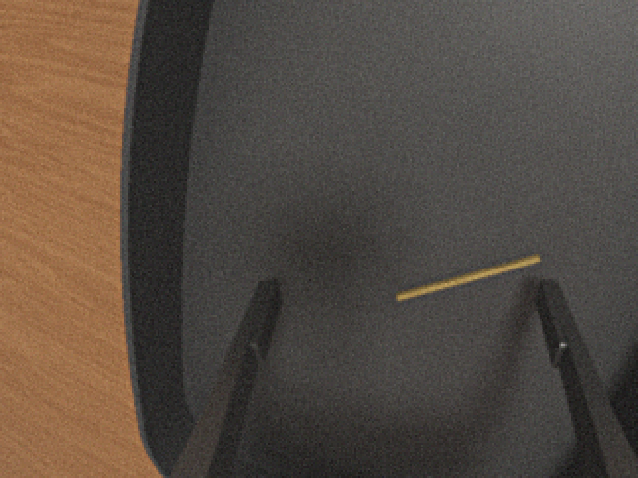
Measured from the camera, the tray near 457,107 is 139 millimetres away.
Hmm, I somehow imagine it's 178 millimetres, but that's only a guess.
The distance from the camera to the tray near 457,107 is 139 millimetres.
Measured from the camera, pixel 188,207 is 184 millimetres away.
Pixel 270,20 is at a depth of 147 millimetres.
